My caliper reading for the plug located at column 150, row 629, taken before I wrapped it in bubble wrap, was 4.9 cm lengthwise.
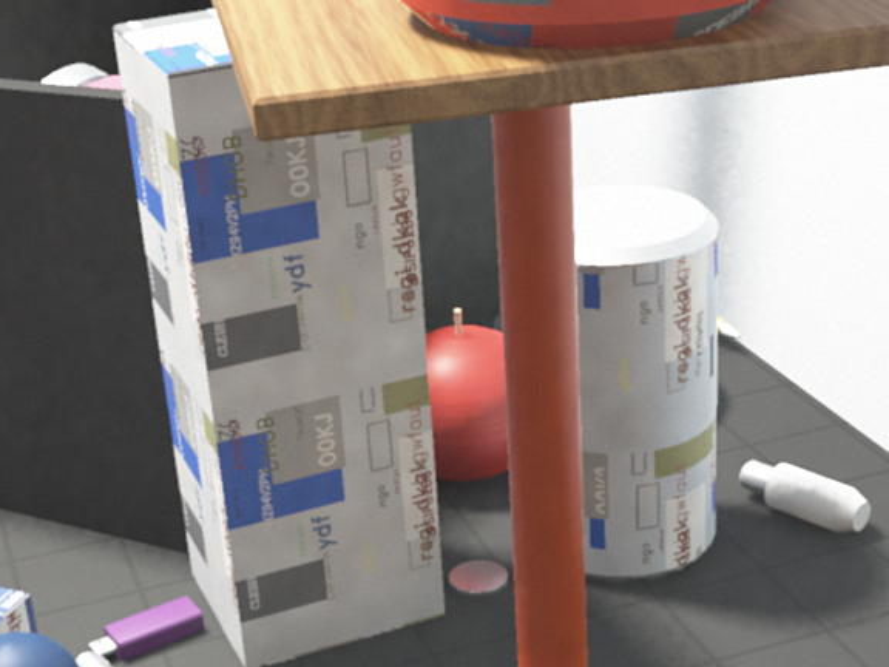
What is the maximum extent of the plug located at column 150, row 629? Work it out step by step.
Real size = 4.9 cm (given)
So the length is 4.9 cm.
